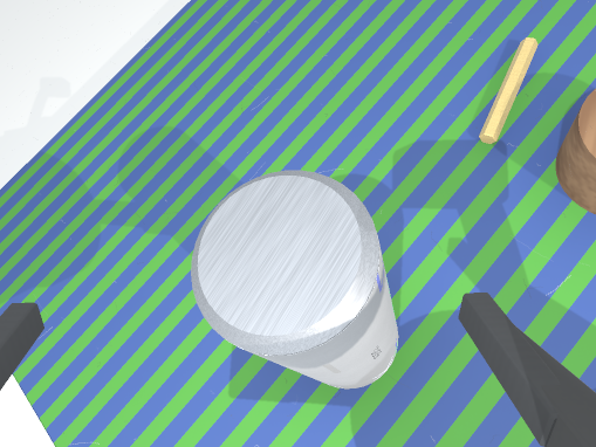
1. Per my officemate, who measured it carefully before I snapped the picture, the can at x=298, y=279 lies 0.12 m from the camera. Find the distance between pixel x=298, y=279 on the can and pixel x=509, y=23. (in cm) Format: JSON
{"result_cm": 29.2}
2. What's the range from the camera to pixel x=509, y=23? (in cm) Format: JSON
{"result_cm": 31.6}
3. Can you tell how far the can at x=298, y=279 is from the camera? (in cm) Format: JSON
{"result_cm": 12}
